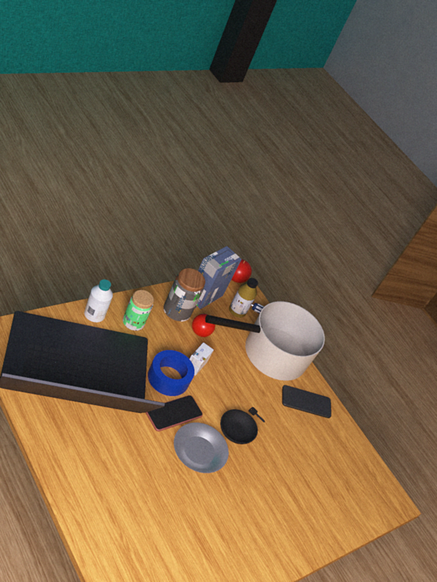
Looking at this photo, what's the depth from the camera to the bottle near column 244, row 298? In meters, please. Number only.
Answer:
2.22
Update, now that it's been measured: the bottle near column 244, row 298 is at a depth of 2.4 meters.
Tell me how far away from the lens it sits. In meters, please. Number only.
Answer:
2.4
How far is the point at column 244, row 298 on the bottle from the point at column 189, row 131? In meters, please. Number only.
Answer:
2.43
